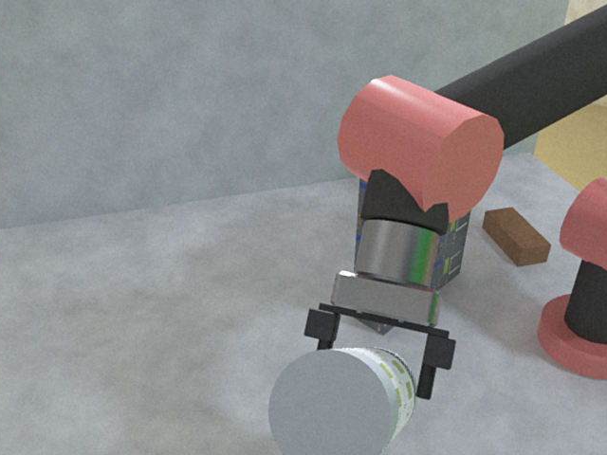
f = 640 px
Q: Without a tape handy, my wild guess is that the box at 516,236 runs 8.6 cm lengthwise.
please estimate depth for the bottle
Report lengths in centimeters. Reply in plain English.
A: The distance between the lens and the bottle is 38.6cm.
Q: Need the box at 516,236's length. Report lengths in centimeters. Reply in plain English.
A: The longest visible dimension of the box at 516,236 is 11.5cm.
